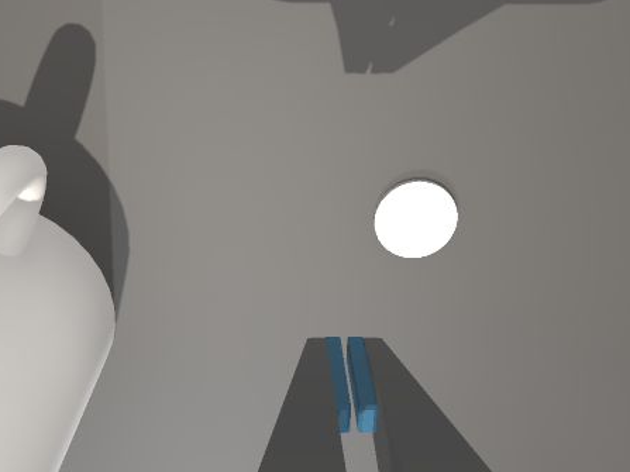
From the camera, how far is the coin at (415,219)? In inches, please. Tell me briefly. The distance from the camera to the coin at (415,219) is 7.6 inches.
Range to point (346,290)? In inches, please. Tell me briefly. The camera sees point (346,290) at a depth of 8 inches.
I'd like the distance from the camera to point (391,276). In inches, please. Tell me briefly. Point (391,276) has a depth from the camera of 8 inches.
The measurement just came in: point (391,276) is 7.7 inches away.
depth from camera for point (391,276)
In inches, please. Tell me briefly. In camera coordinates, point (391,276) has a depth of 7.7 inches.
